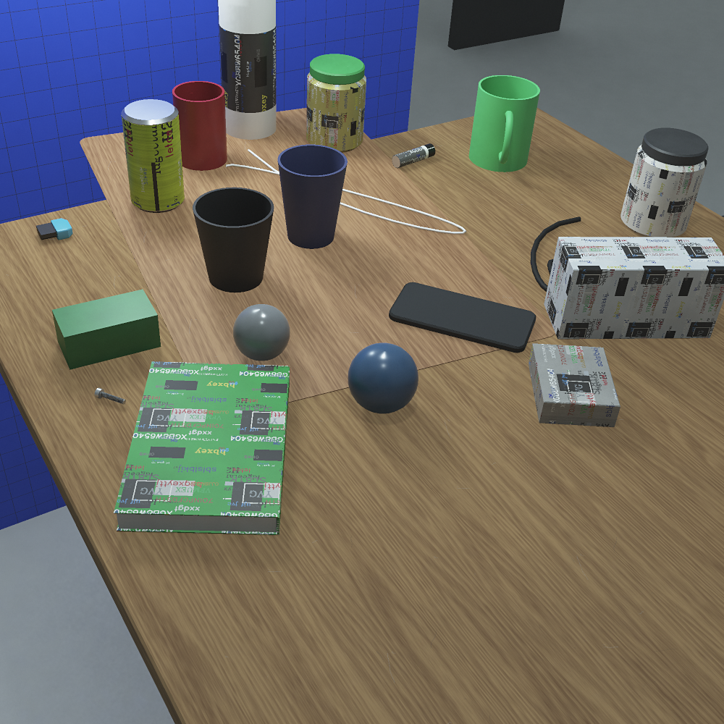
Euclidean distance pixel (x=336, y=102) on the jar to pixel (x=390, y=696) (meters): 0.84
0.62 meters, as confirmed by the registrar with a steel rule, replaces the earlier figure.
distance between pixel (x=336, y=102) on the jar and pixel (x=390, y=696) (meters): 0.62
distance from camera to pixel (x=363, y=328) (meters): 0.74
